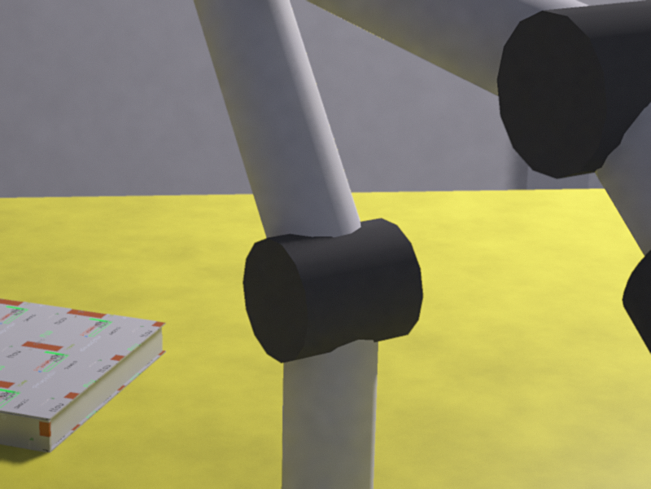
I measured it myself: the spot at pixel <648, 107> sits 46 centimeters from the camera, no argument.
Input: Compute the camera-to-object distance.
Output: 46 centimeters
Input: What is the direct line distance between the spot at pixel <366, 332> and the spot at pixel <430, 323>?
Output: about 35 centimeters
